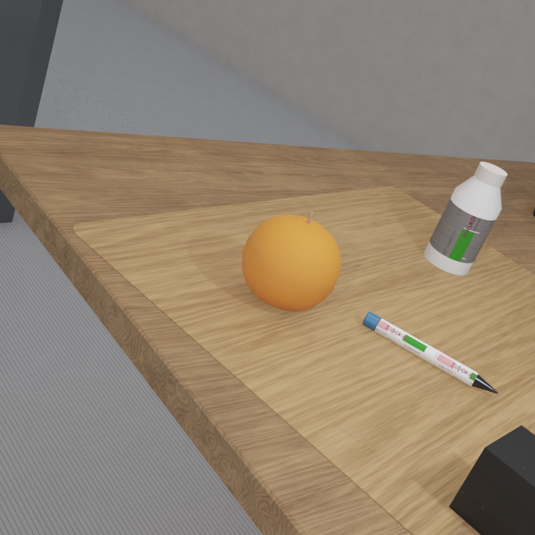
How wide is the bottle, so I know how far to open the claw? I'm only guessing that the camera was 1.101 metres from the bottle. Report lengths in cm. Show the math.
Depth ≈ 84.4 cm
Edge pixels: (446, 206), (491, 228)
Size in the image = √((491 − 446)² + (228 − 206)²) = 50 px
Focal length ≈ 820 px
Real size = depth × size in the image / focal length = 84.4 × 50 / 820 = 5.1 cm
